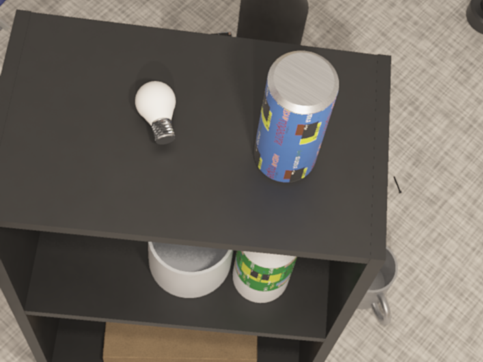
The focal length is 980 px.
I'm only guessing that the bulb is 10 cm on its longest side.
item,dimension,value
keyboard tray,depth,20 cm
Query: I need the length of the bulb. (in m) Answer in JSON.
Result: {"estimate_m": 0.048}
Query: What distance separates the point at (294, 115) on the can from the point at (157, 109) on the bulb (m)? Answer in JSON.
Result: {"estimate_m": 0.15}
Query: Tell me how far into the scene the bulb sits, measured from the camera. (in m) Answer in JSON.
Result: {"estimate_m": 0.811}
